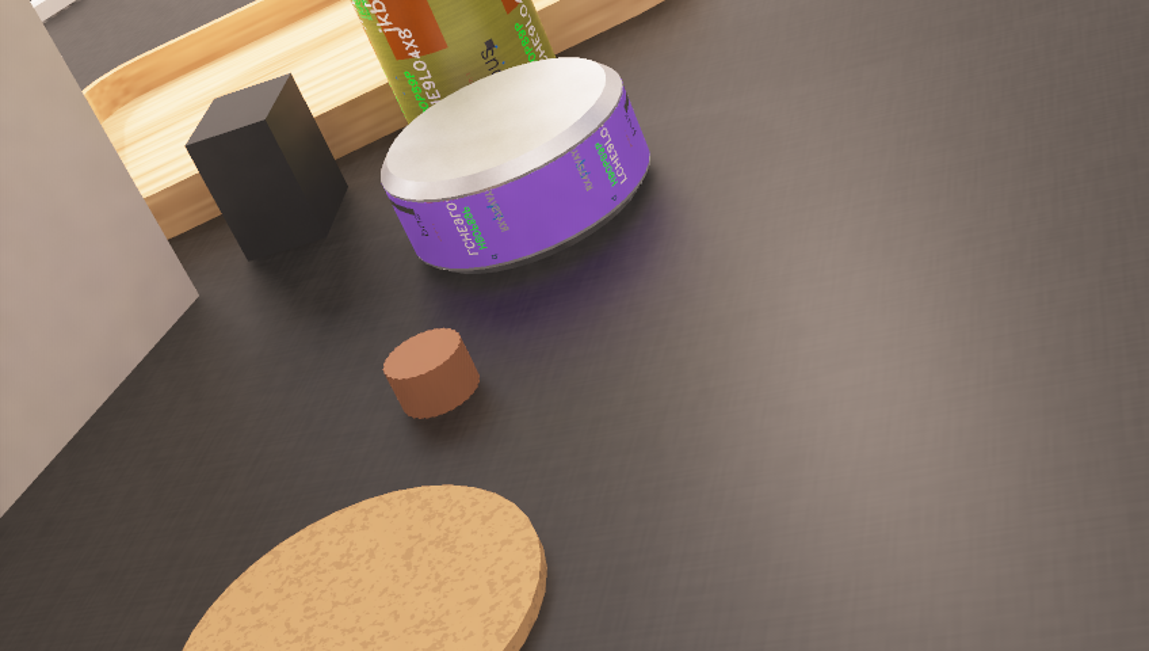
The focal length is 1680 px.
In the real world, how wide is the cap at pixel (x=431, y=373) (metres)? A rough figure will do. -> About 0.02 meters.
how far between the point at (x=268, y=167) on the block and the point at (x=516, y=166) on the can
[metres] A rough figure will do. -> About 0.12 meters.
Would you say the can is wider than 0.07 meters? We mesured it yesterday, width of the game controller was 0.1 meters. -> Yes.
